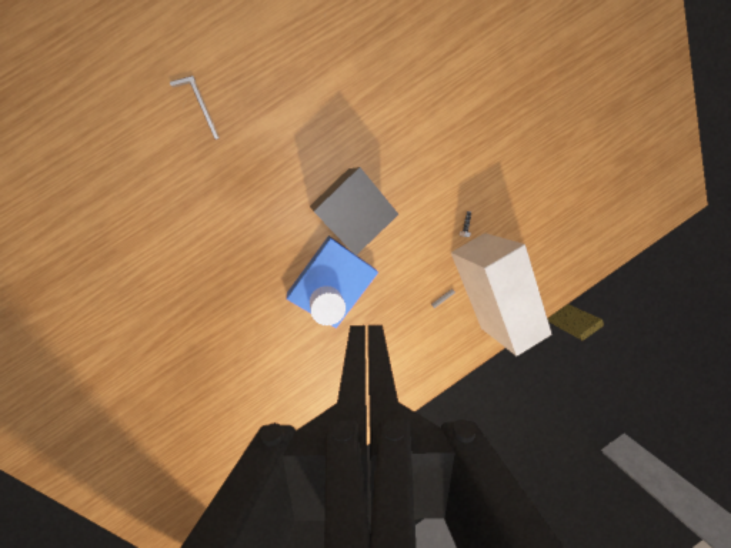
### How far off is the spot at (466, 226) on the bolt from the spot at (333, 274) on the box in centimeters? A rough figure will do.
17 cm

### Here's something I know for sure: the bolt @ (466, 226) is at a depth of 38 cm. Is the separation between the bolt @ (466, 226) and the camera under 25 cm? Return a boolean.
false

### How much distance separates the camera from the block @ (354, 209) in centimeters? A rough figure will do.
29 cm

